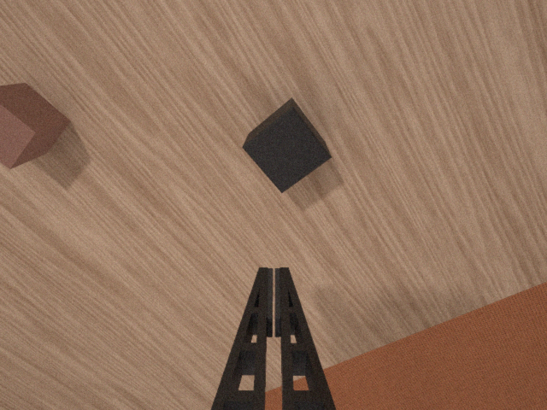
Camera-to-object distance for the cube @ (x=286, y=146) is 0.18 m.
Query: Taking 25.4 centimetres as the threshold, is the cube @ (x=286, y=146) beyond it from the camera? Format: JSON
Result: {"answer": false}
